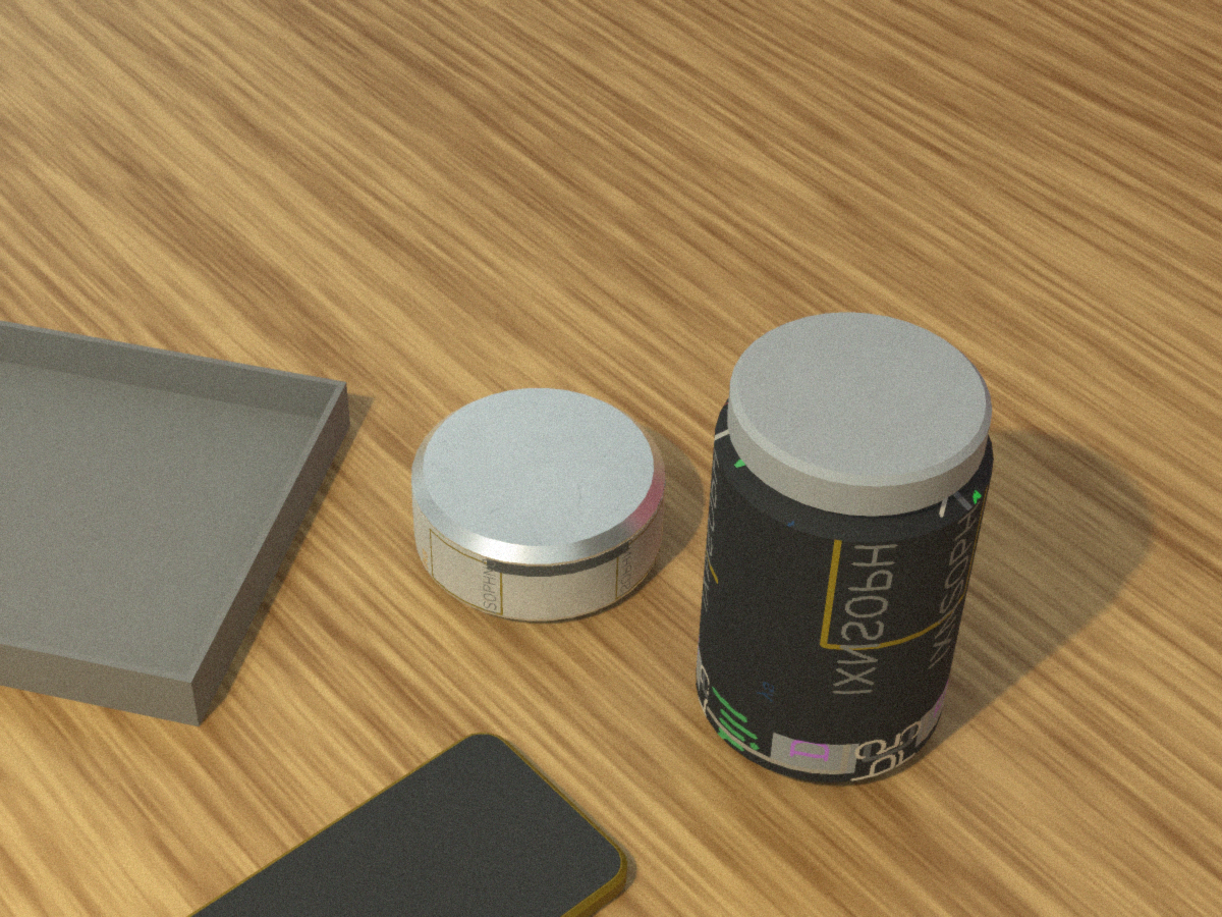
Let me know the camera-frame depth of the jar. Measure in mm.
~540 mm.
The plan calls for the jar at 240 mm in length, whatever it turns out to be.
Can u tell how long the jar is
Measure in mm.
~143 mm.
